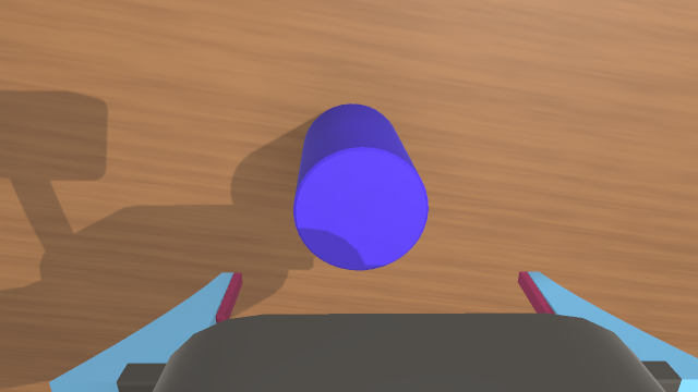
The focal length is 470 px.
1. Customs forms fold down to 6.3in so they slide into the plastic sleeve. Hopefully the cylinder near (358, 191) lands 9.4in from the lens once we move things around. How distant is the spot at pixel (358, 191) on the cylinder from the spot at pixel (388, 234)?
~0.8in
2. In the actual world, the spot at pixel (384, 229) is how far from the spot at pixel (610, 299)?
~7.5in
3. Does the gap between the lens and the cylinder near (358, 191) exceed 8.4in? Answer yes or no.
no
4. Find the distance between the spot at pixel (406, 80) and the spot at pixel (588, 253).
~5.8in
